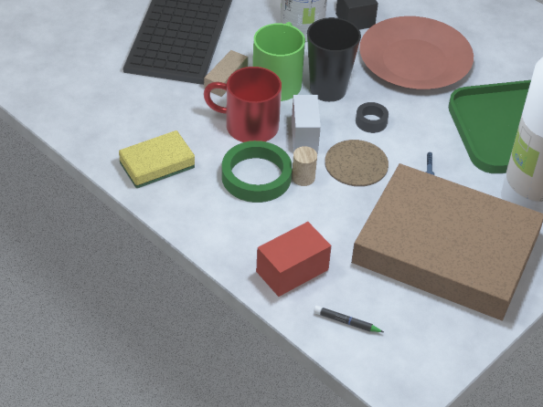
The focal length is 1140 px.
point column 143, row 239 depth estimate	8.1 ft
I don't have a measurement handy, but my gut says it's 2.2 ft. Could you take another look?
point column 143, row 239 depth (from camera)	8.1 ft
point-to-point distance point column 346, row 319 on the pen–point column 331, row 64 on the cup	1.4 ft
